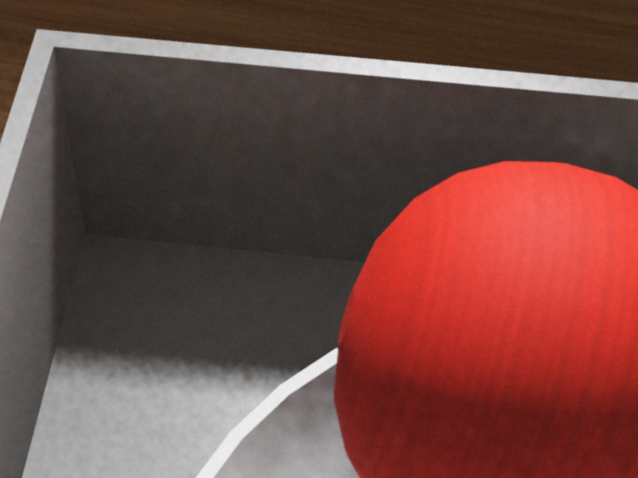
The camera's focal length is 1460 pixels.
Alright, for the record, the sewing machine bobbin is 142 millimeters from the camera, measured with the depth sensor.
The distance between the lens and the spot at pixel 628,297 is 254 millimeters.
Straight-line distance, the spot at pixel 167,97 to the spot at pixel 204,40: 102 millimeters.
